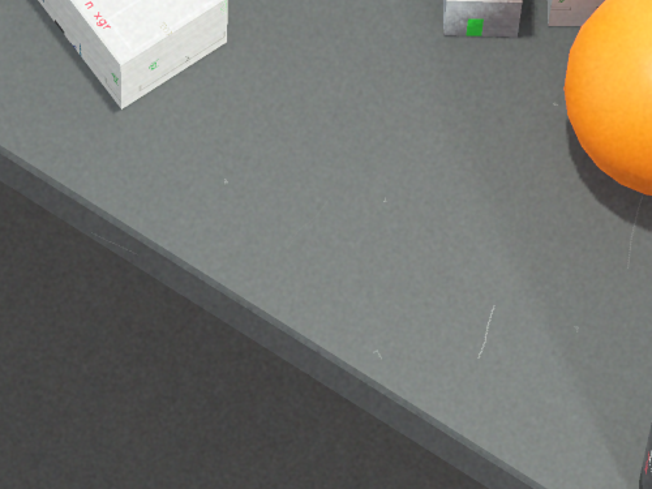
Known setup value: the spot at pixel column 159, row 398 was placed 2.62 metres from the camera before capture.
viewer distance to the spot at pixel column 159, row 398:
2.62 metres
